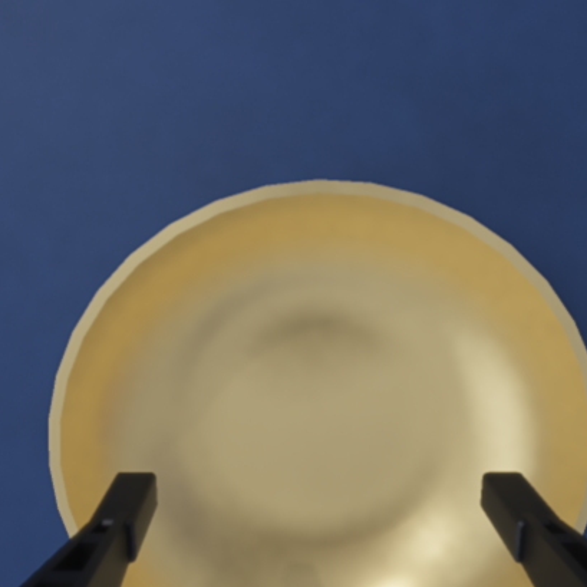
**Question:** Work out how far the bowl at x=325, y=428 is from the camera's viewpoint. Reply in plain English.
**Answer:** The depth at the bowl at x=325, y=428 is 0.163 m.

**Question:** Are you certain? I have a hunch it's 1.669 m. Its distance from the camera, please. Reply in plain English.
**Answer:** The camera is separated from the bowl at x=325, y=428 by 0.163 m.

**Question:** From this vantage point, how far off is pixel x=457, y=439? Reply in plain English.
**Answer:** Pixel x=457, y=439 sits 0.16 m from the camera.

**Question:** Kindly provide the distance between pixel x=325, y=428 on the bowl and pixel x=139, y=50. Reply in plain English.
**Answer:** A string stretched from pixel x=325, y=428 on the bowl to pixel x=139, y=50 would measure 0.135 m.

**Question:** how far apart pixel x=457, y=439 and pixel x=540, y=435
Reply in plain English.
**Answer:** From pixel x=457, y=439 to pixel x=540, y=435 it is 0.026 m.

